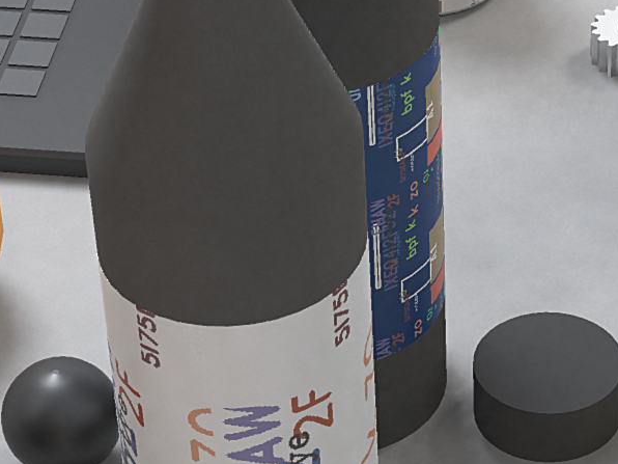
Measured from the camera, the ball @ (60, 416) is 35.3 inches away.
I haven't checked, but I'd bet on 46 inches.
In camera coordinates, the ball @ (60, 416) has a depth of 35.3 inches.
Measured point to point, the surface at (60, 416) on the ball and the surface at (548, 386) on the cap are 6.3 inches apart.
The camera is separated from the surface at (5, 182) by 41.3 inches.
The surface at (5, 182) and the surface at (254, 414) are 11.9 inches apart.
